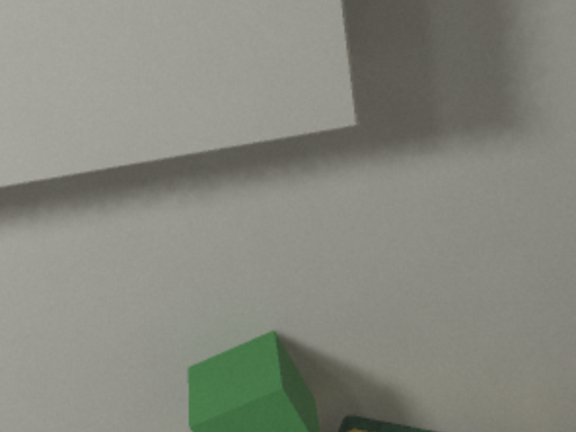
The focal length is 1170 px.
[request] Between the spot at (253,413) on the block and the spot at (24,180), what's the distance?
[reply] 98 mm
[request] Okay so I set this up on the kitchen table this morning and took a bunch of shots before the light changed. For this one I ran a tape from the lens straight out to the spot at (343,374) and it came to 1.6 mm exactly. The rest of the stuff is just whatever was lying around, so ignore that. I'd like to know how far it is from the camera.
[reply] I think there's been a mix-up: it looks like 365 mm, not 1.6 mm.
